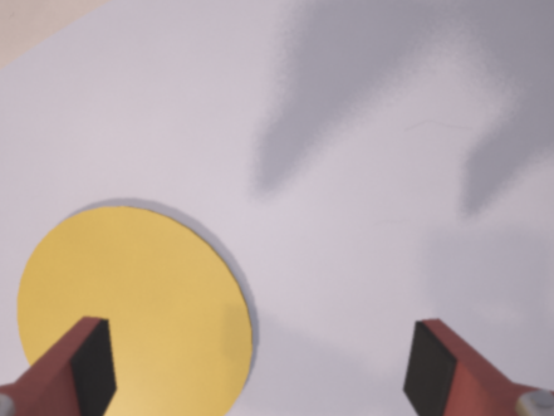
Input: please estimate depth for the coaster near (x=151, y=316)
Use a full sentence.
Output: Seen from the camera, the coaster near (x=151, y=316) lies at a depth of 14.6 centimeters.
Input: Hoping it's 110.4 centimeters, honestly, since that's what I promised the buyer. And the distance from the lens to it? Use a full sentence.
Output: The z-distance from the camera to the coaster near (x=151, y=316) is 14.6 centimeters.
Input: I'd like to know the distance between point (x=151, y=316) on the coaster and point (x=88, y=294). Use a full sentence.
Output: Measured in 3D, the distance from point (x=151, y=316) on the coaster to point (x=88, y=294) is 2.7 centimeters.
